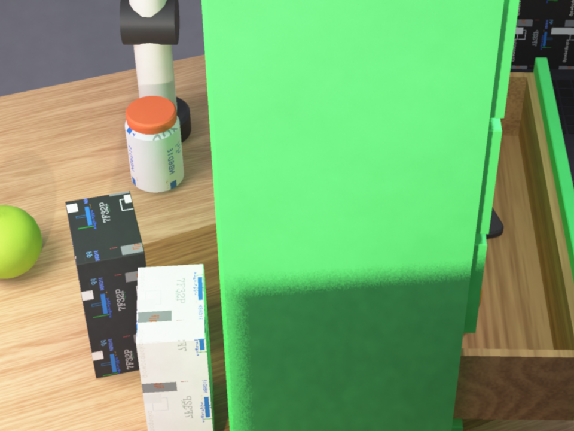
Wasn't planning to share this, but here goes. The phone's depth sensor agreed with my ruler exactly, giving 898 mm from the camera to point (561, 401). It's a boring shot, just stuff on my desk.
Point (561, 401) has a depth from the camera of 898 mm.
